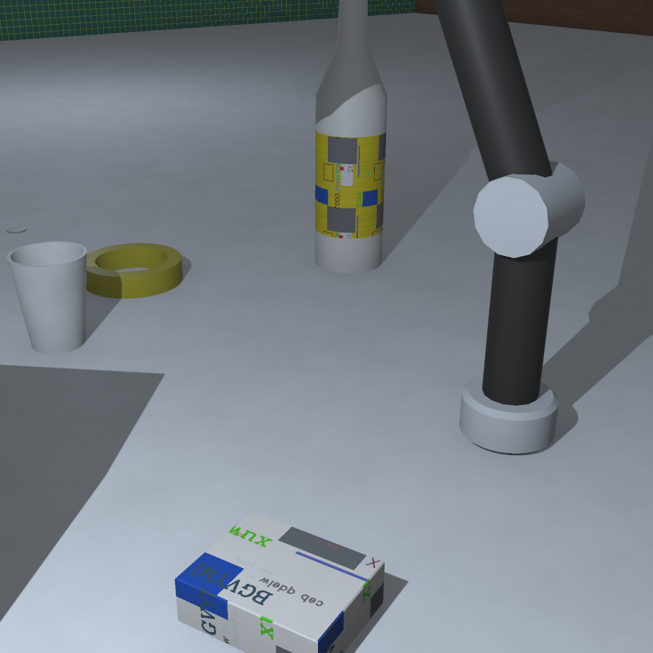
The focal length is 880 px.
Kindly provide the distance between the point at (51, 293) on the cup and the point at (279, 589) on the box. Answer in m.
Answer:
0.395 meters
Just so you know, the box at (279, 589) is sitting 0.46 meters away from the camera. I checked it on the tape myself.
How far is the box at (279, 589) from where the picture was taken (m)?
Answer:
0.46 meters
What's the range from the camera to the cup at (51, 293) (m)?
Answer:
0.75 meters
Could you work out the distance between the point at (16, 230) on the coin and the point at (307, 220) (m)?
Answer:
0.365 meters
